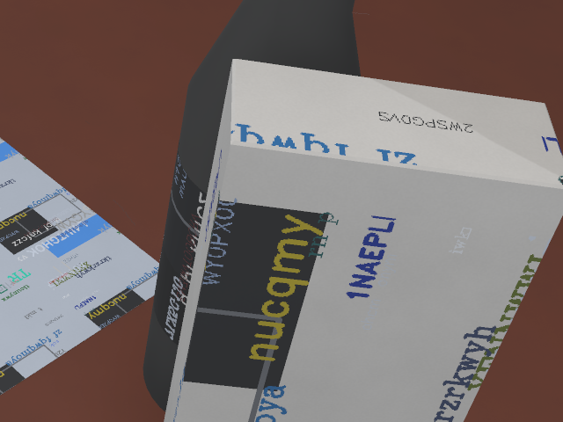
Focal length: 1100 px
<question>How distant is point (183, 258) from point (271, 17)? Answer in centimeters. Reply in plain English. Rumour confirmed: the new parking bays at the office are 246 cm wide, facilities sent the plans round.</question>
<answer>9.8 cm</answer>
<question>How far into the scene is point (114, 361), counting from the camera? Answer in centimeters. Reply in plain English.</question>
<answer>About 44.5 cm.</answer>
